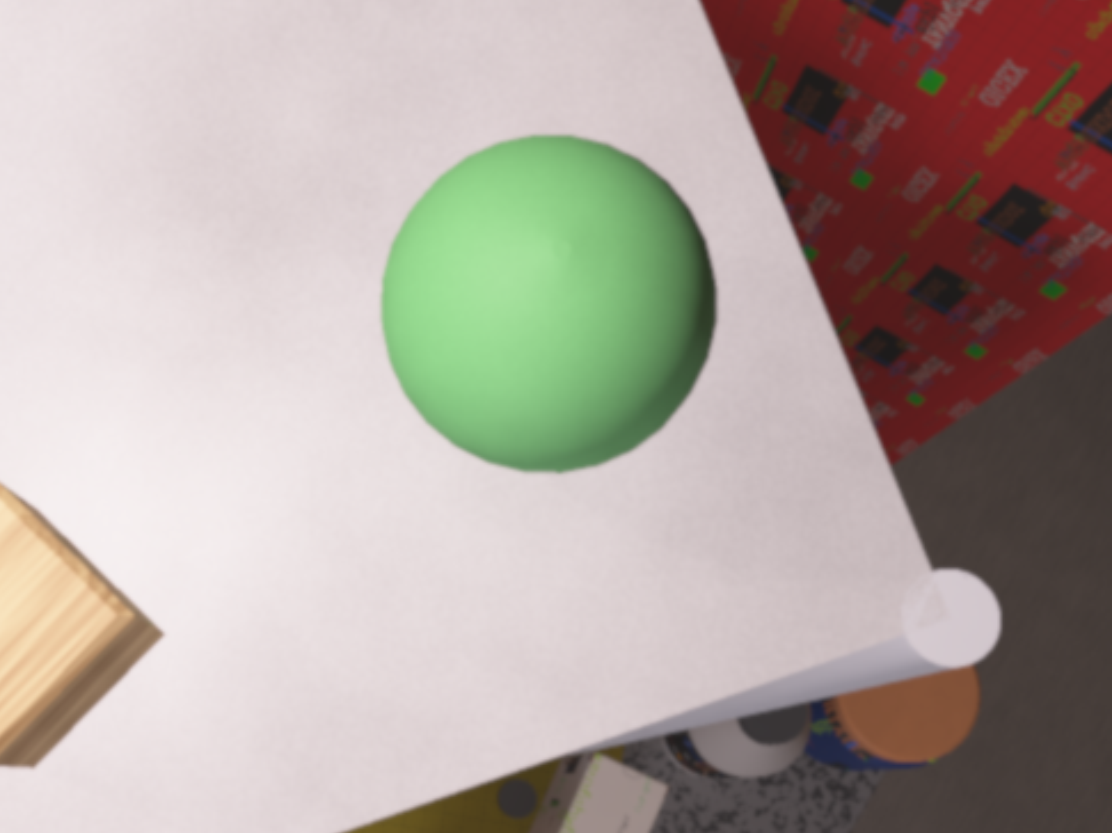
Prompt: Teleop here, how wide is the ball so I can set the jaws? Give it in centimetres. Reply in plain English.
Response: For the ball, the width is 4 cm.

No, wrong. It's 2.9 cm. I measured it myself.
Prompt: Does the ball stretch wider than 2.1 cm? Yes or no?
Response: yes

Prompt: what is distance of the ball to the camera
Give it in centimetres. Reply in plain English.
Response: Relative to the camera, the ball sits at a depth of 12.7 cm.

